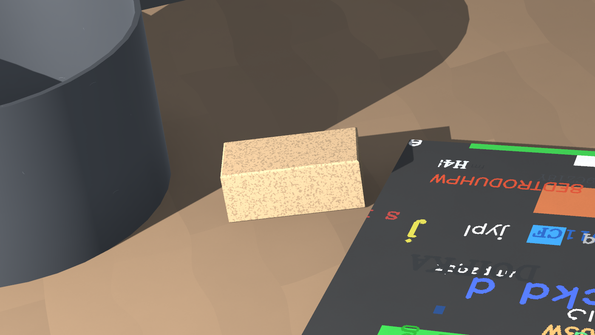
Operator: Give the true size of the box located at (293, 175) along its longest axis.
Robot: 7 cm
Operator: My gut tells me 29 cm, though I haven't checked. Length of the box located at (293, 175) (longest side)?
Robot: 7 cm
